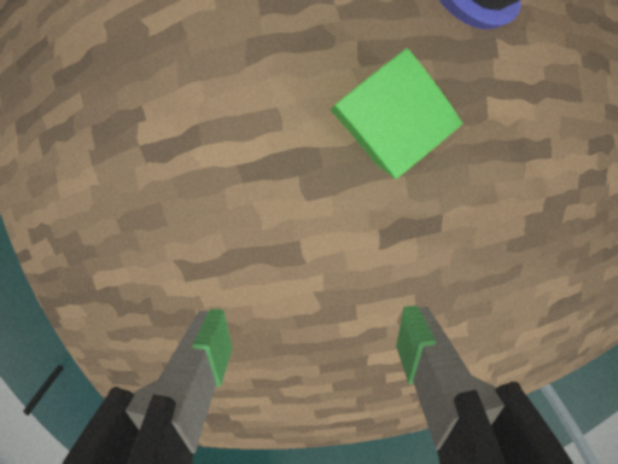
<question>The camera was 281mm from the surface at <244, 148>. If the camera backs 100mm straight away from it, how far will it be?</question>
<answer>381mm</answer>
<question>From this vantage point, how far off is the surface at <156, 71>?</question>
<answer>249mm</answer>
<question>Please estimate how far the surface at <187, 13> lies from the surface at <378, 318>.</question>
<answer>420mm</answer>
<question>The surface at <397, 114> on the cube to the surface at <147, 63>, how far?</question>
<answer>262mm</answer>
